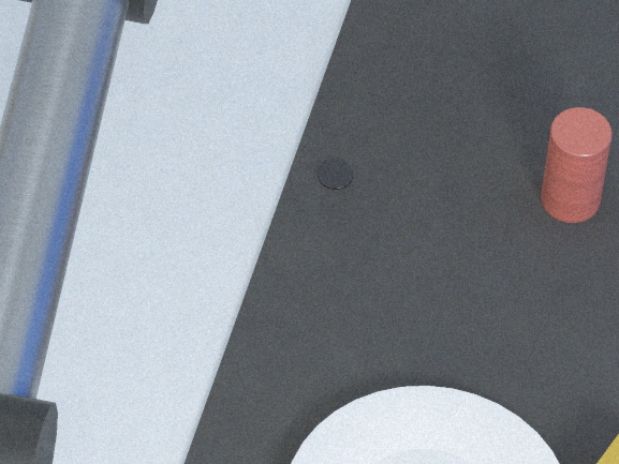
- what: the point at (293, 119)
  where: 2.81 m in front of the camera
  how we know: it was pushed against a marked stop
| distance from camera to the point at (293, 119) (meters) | 2.81 |
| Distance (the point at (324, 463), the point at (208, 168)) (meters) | 0.27 |
